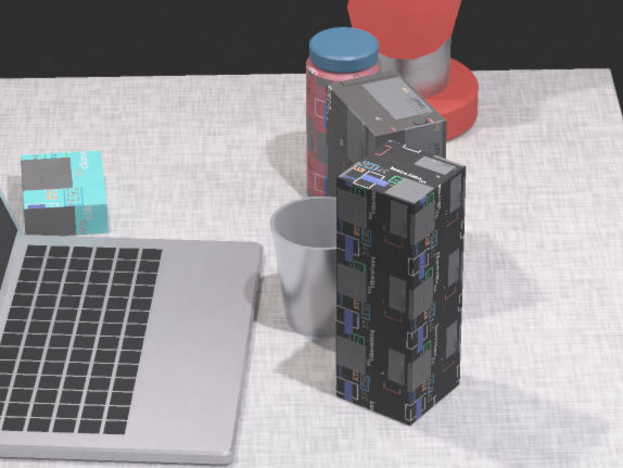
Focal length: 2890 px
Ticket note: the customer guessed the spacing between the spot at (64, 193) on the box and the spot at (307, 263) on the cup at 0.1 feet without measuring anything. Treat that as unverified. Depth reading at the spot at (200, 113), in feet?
8.5 feet.
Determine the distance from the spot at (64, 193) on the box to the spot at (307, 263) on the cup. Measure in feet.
0.9 feet.
